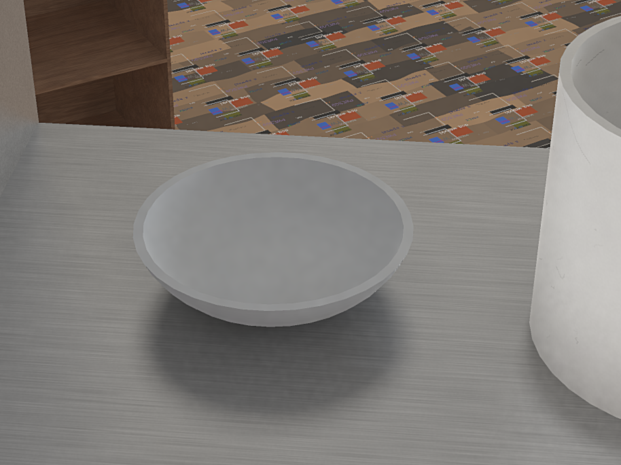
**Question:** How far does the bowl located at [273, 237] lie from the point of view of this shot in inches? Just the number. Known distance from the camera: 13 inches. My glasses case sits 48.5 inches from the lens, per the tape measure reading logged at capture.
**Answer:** 13

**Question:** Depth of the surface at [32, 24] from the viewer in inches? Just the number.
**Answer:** 63.6

